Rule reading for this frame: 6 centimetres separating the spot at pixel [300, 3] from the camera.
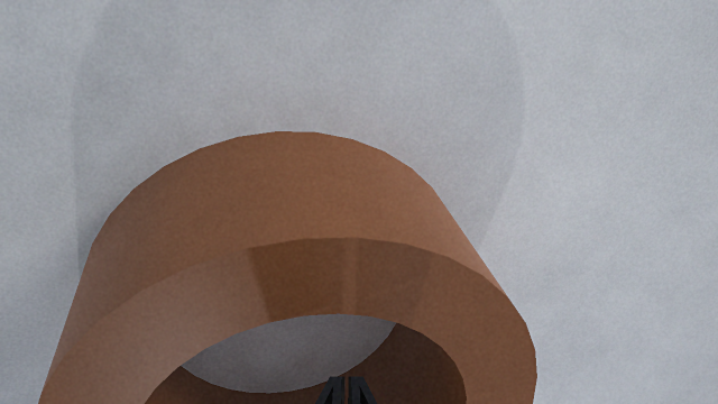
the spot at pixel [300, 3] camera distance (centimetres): 6
